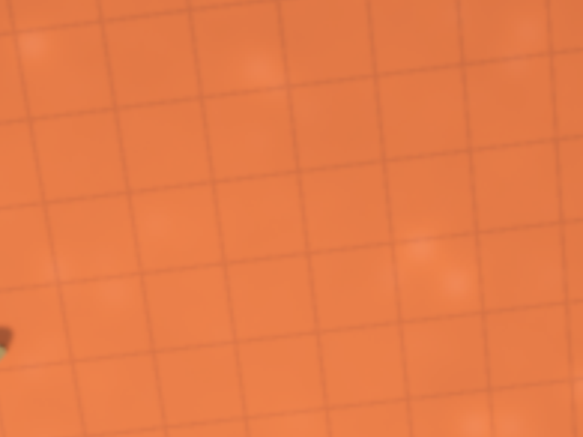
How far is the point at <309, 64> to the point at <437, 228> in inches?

2.6

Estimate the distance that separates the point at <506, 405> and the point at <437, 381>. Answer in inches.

1

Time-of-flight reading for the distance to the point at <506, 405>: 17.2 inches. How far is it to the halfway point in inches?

8.6

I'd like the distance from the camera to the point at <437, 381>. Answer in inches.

17.1

